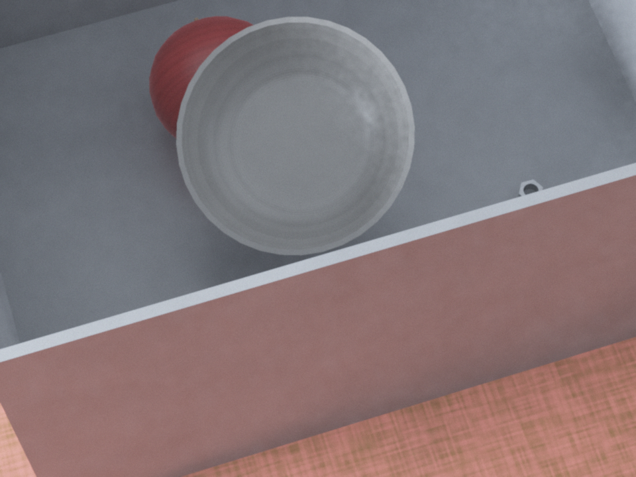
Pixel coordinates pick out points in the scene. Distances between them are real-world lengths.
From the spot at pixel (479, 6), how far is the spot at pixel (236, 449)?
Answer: 32.5 centimeters
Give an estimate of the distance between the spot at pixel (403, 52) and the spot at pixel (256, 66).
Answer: 13.1 centimeters
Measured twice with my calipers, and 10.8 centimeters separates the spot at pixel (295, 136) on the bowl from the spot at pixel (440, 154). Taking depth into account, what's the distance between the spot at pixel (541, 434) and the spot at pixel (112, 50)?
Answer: 35.4 centimeters
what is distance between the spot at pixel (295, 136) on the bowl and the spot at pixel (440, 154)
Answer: 10.8 centimeters
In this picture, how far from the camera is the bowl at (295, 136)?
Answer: 97.6 centimeters
